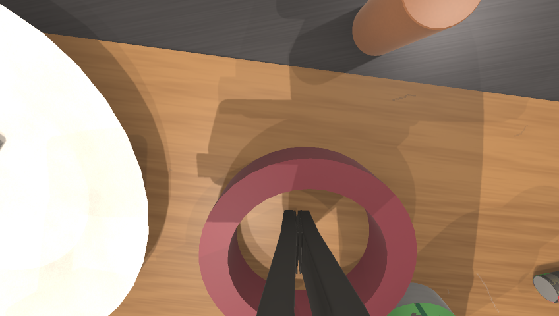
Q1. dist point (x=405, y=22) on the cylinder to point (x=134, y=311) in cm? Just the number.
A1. 20.7

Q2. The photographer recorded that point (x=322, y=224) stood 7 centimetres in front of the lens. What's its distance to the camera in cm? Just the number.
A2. 7

